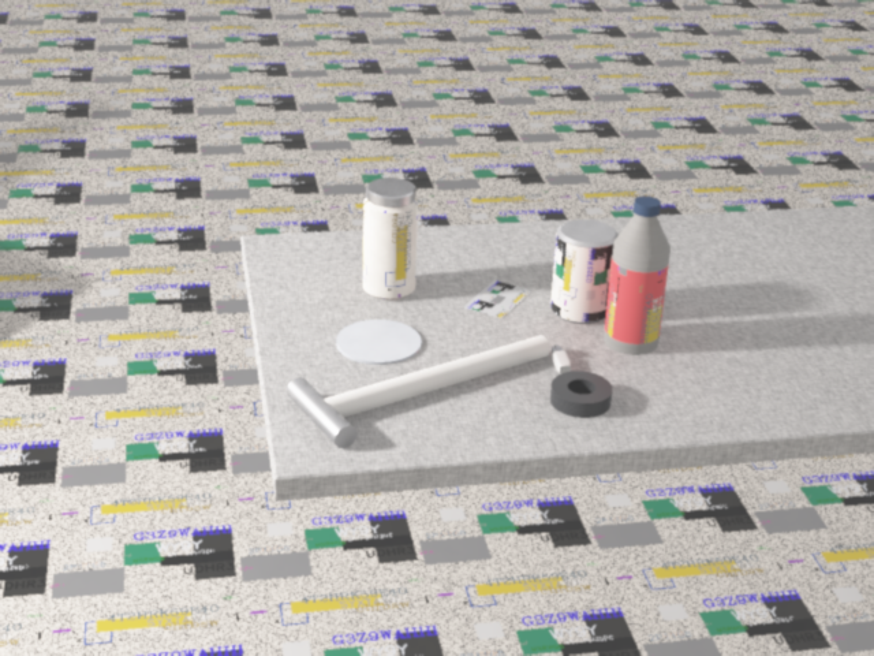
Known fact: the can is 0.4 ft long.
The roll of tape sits 4.9 ft from the camera.
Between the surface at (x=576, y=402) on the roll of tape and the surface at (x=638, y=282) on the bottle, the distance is 0.6 ft.
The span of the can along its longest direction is 0.4 ft.
